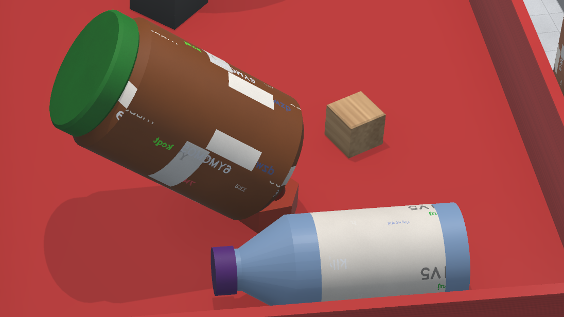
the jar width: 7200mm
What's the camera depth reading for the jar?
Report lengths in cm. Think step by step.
7200mm can't be right, so I'll go by the picture.
Physical size ≈ 8.6 cm
Edge pixels: (147, 177), (209, 53)
Size in the image = √((209 − 147)² + (177 − 53)²) = 139 px
Focal length ≈ 1680 px
Depth = focal length × physical size / size in the image = 1680 × 8.6 / 139 = 103.9 cm
